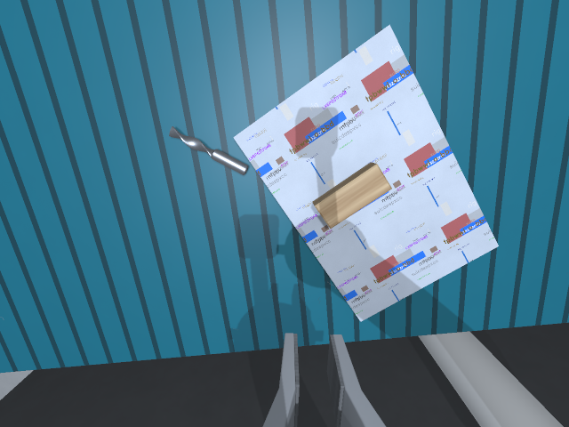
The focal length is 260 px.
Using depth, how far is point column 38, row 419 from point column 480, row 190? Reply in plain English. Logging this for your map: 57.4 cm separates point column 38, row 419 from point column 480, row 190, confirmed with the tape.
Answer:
It comes to 57.4 cm.
